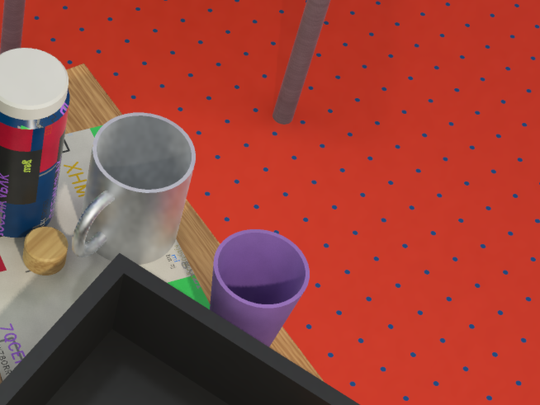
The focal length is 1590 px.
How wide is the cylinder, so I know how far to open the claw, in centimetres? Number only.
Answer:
3.3
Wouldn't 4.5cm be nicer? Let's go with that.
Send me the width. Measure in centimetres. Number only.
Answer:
3.3
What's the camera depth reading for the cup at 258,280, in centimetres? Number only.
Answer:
117.3
